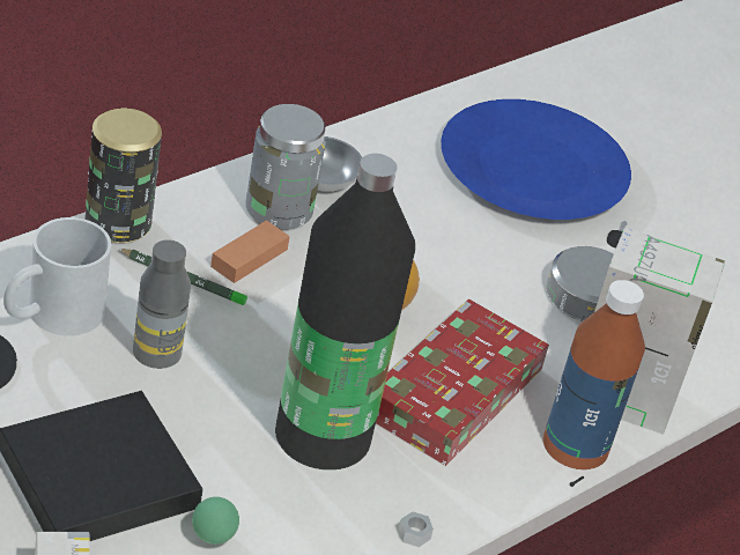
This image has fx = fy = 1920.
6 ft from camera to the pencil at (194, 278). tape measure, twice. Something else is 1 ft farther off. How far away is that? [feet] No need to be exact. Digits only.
7
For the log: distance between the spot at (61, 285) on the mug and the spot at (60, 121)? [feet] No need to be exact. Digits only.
4
